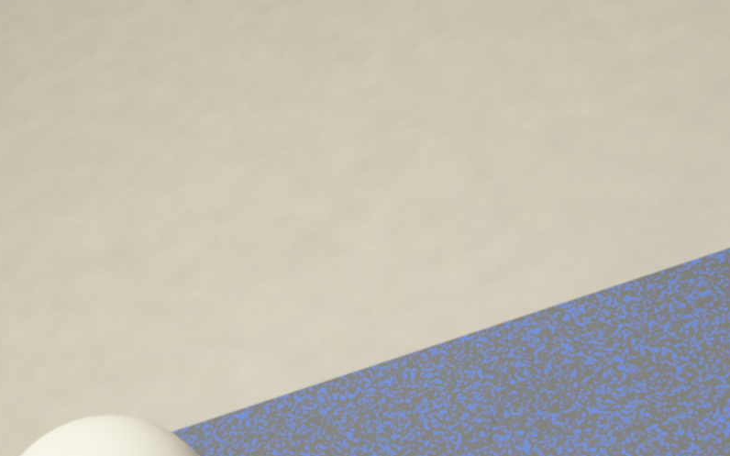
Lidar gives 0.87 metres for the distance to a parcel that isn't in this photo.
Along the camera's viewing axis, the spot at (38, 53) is 2.21 metres out.
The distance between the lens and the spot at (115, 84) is 2.02 metres.
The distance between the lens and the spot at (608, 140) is 1.5 metres.
